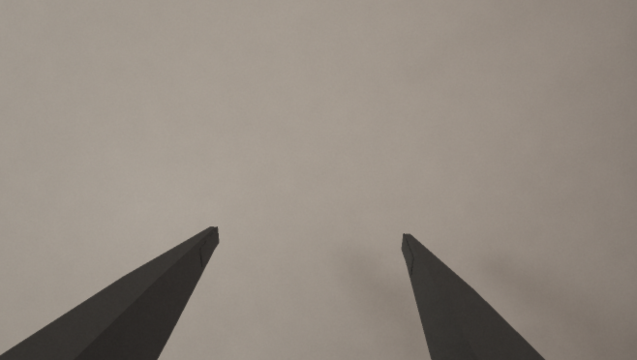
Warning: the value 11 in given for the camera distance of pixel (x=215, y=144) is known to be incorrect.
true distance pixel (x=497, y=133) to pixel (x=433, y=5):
4.3 in
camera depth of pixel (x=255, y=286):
8.4 in
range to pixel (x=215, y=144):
9.4 in
